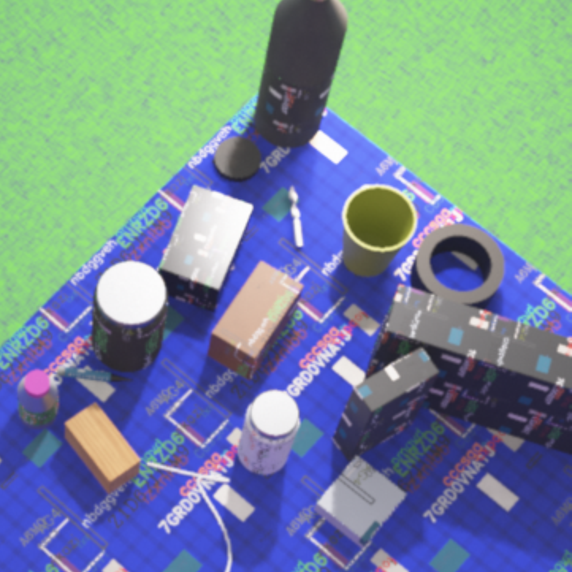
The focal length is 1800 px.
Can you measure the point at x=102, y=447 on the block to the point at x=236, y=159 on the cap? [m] Approx. 0.44 meters.
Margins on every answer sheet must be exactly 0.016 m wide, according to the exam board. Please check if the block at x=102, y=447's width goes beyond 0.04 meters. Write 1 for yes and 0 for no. 1
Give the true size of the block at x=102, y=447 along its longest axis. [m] Approx. 0.1 meters.
